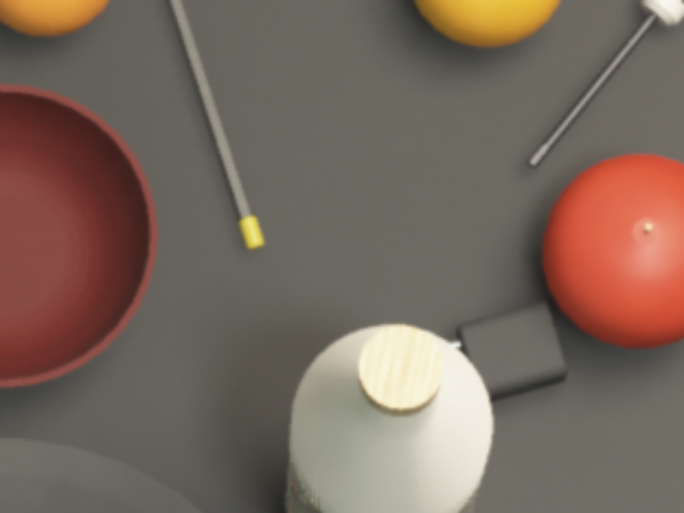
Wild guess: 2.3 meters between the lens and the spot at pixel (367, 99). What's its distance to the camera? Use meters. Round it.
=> 2.2
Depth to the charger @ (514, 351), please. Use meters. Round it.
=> 2.2
